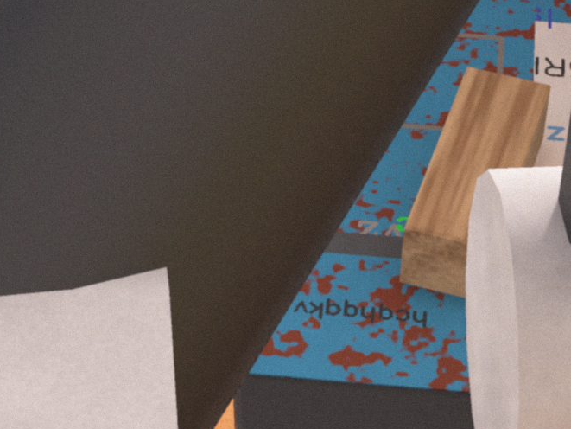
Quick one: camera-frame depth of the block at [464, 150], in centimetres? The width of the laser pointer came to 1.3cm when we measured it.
102cm.
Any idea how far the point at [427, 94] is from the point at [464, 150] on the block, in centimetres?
7.7cm.
